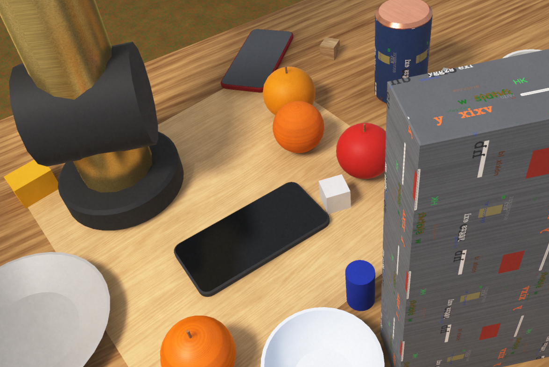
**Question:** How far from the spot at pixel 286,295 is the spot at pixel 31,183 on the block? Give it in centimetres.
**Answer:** 34 cm.

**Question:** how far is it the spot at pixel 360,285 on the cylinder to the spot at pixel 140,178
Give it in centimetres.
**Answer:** 28.6 cm.

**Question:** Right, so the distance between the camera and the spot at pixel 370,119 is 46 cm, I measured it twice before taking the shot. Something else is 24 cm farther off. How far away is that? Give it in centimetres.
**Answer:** 70 cm.

